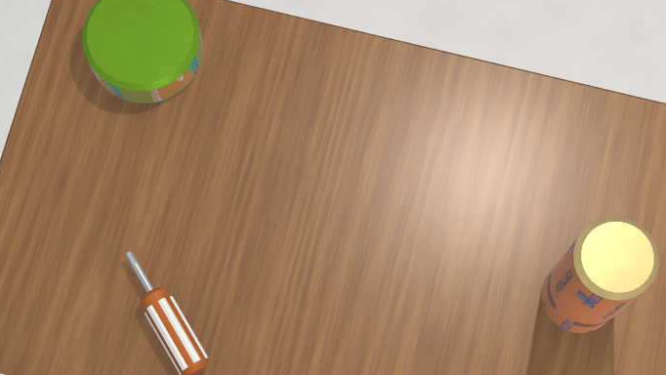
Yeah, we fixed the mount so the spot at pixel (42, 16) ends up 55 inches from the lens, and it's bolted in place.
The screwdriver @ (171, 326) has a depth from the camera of 30 inches.
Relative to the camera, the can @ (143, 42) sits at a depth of 31 inches.
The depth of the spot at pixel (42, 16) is 55 inches.
